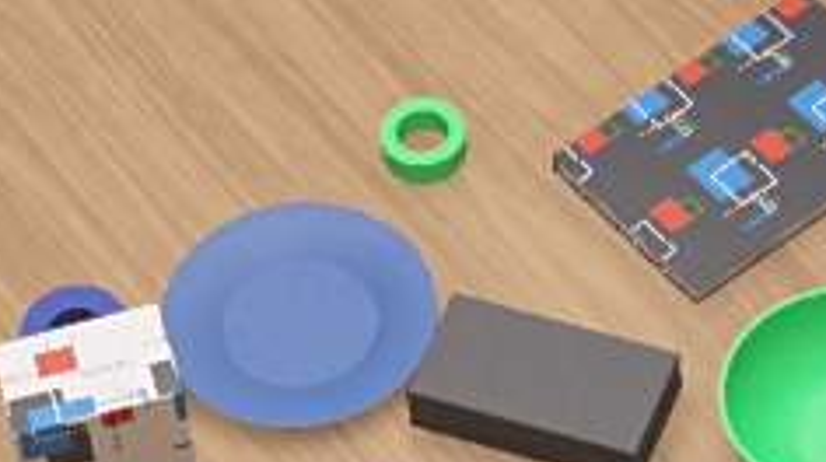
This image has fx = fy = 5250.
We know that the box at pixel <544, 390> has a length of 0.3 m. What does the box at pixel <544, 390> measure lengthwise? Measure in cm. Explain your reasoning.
Real size ≈ 30.0 cm (your figure)
There's nothing to calculate: the length is 30.0 cm.
